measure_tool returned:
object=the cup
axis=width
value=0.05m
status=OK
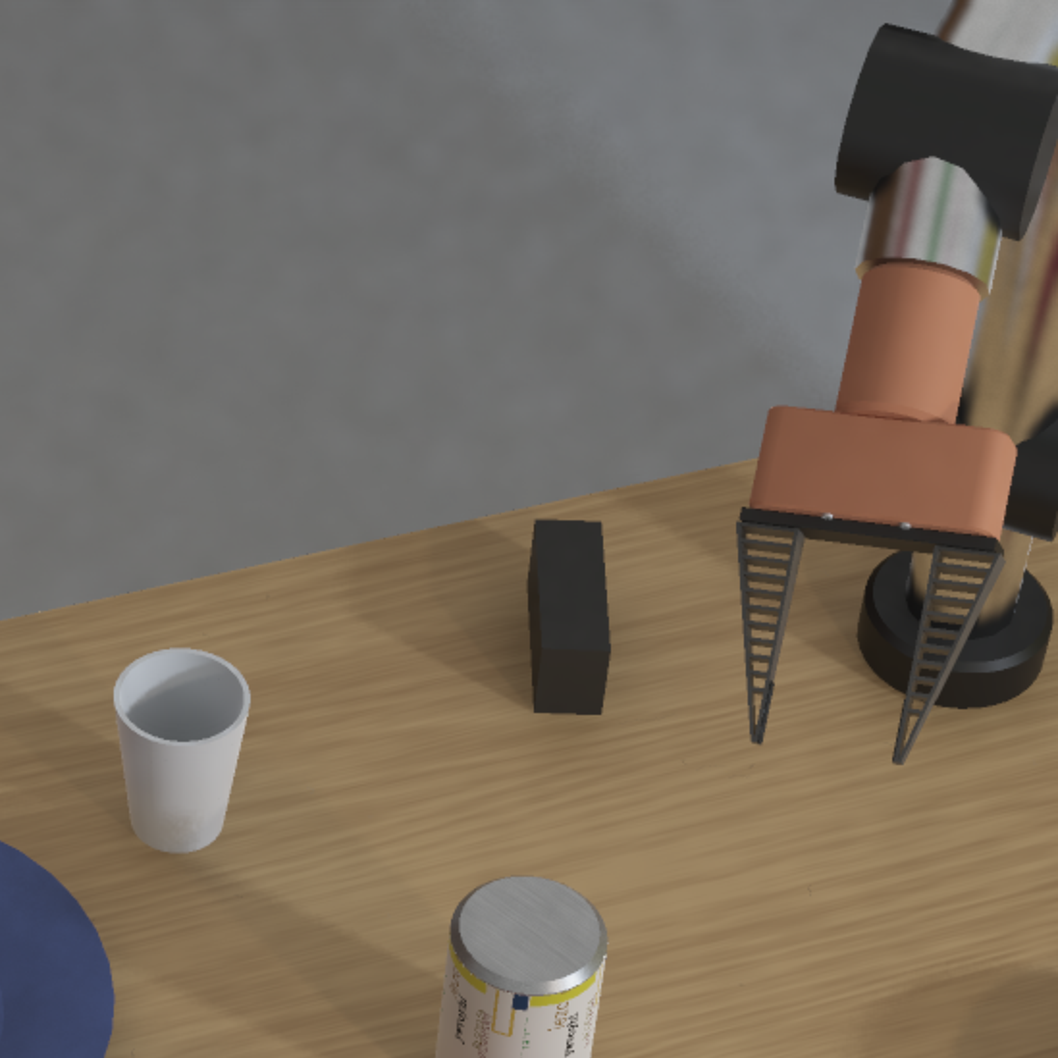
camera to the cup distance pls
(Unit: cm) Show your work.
Actual span = 5.0 cm (given)
Endpoints: (119, 736), (236, 762)
Span in the image = √((236 - 119)² + (762 - 736)²) = 120 px
Focal length ≈ 4100 px
Depth = focal length · actual span / span in the image = 4100 · 5.0 / 120 = 170.8 cm
